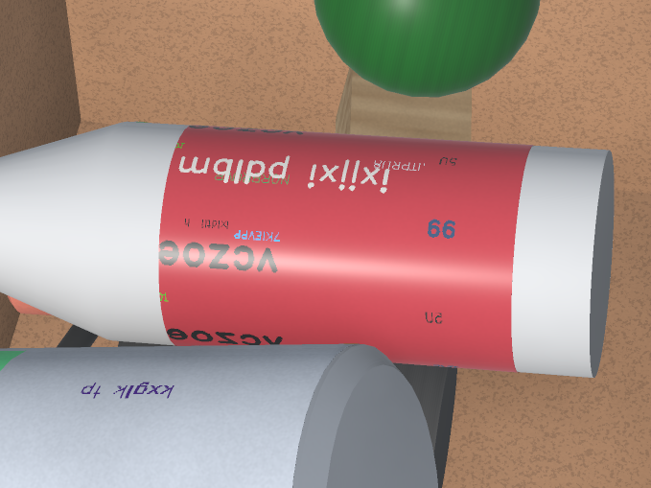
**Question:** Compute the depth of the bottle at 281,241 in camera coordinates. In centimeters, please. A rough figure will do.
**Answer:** 53

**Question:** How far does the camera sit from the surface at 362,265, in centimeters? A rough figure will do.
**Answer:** 52

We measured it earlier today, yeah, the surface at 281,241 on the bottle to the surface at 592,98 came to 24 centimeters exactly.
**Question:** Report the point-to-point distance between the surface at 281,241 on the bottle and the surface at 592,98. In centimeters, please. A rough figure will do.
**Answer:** 24

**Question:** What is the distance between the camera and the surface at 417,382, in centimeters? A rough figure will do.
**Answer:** 65

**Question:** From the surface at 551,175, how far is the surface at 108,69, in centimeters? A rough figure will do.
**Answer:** 27

